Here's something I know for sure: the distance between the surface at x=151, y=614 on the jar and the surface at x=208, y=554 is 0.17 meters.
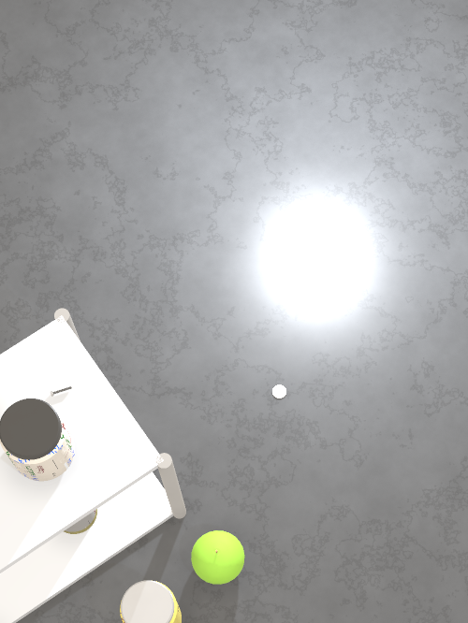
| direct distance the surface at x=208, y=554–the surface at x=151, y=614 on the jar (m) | 0.17 |
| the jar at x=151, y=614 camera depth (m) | 2.36 |
